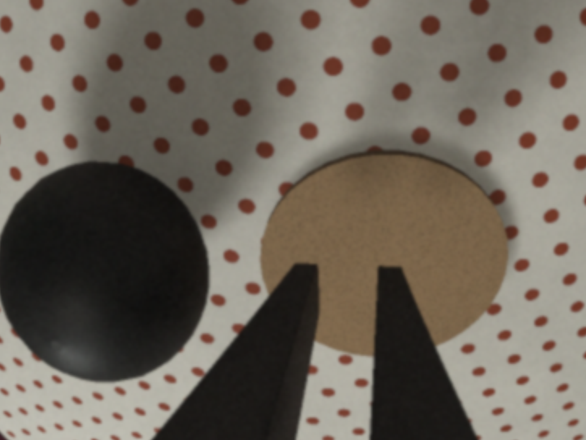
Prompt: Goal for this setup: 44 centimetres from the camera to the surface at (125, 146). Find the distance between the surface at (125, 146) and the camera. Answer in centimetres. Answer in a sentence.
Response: Measured from the camera, the surface at (125, 146) is 17.6 centimetres away.

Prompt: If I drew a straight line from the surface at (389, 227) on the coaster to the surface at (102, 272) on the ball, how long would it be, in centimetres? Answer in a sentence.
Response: Going straight from the surface at (389, 227) on the coaster to the surface at (102, 272) on the ball covers 9.1 centimetres.

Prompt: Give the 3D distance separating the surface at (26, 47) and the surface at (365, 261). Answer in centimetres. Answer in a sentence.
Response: The vector from the surface at (26, 47) to the surface at (365, 261) has a length of 13.5 centimetres.

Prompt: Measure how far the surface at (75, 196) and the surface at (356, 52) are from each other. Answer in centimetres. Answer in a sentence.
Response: A straight line from the surface at (75, 196) to the surface at (356, 52) would be 8.8 centimetres long.

